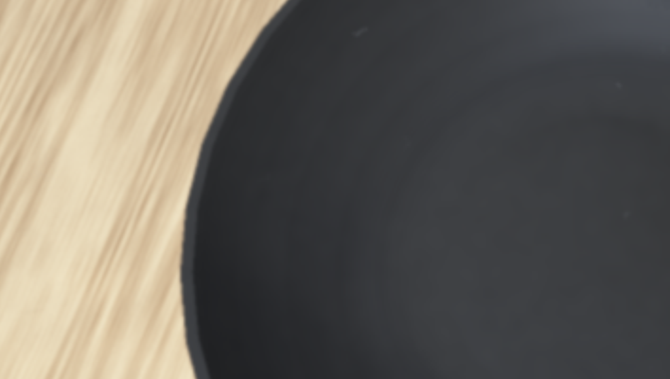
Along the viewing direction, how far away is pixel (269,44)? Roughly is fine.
About 20 cm.

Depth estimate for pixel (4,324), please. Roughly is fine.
Pixel (4,324) sits about 25 cm away.

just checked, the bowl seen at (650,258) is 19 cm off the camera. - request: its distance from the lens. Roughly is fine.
According to the information above, 19 cm.

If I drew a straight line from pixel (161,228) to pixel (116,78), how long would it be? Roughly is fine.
It comes to 5 cm.

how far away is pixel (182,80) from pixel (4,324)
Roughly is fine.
It comes to 8 cm.

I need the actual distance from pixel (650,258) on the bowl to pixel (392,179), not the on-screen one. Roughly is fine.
Straight line: 7 cm.

